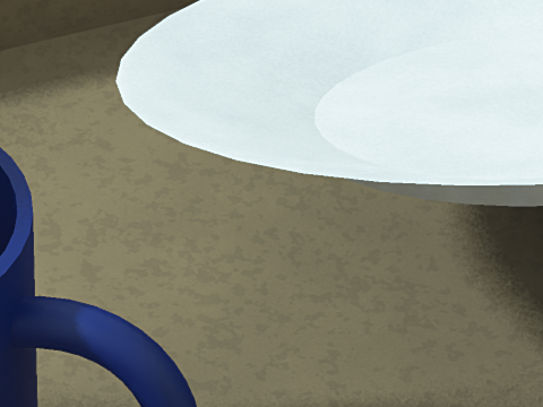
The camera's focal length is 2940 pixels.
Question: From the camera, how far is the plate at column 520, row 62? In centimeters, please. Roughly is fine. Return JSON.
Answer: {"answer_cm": 66}

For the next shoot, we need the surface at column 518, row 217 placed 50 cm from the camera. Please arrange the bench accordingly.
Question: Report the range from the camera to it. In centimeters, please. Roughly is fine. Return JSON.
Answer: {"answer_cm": 71}

